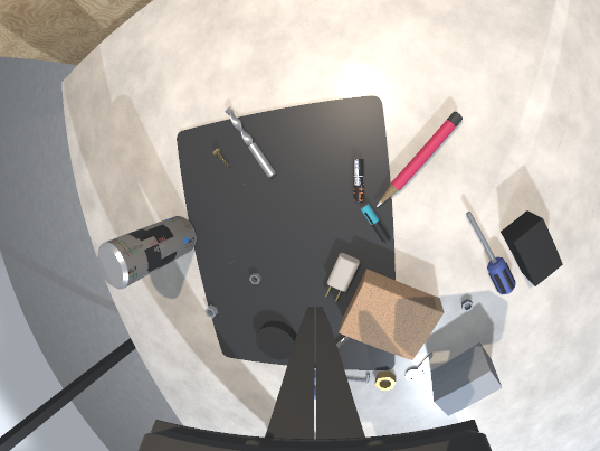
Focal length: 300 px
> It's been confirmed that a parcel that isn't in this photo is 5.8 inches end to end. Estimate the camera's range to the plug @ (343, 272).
The camera sees the plug @ (343, 272) at a depth of 13 inches.
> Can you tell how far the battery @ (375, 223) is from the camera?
The camera sees the battery @ (375, 223) at a depth of 12 inches.
